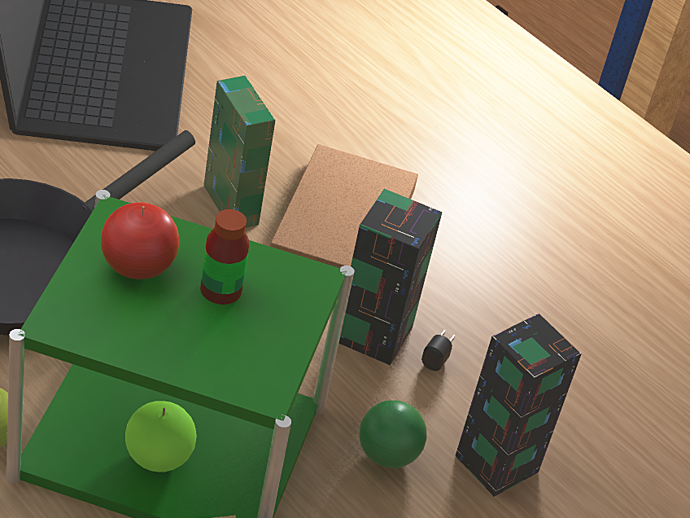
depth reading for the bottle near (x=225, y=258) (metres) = 1.68
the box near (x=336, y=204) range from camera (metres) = 2.14
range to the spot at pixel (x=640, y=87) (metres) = 3.23
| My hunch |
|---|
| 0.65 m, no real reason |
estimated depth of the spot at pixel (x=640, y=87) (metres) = 3.23
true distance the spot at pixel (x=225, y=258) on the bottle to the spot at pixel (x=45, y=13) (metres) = 0.82
